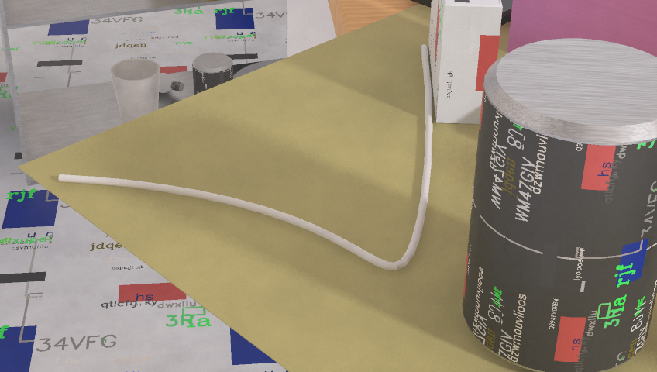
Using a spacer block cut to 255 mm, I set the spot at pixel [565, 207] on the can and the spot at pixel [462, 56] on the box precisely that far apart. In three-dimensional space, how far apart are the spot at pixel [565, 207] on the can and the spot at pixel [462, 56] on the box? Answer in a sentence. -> The answer is 255 mm.
